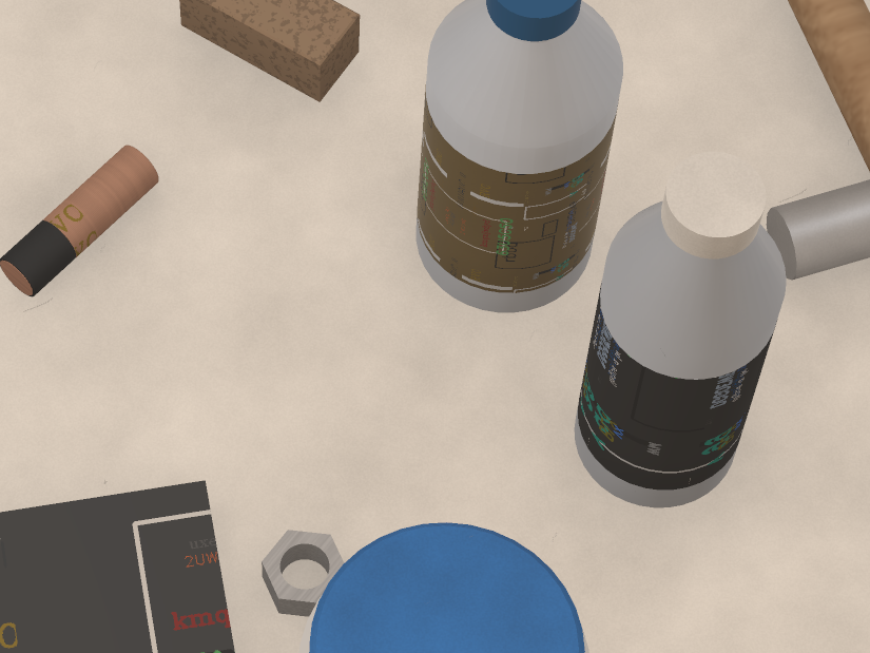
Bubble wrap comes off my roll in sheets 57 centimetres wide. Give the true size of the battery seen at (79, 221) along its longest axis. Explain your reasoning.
Distance ≈ 103.6 cm
Edge pixels: (12, 281), (147, 159)
Apparent size = √((147 - 12)² + (281 - 159)²) = 182 px
Focal length ≈ 2870 px
True size = distance · apparent size / focal length = 103.6 · 182 / 2870 = 6.6 cm
